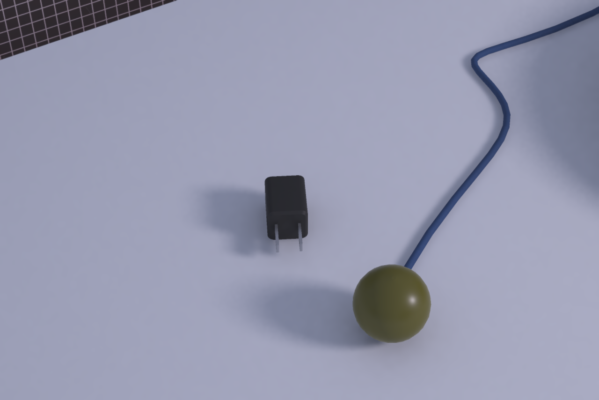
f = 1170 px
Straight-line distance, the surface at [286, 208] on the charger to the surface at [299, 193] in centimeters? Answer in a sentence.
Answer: As the crow flies, the surface at [286, 208] on the charger to the surface at [299, 193] is 1.4 cm.
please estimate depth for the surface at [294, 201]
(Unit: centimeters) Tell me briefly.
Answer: The depth of the surface at [294, 201] is 64.3 cm.
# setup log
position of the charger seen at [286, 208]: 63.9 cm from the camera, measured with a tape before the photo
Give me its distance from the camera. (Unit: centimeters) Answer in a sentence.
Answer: The camera is separated from the charger seen at [286, 208] by 63.9 cm.
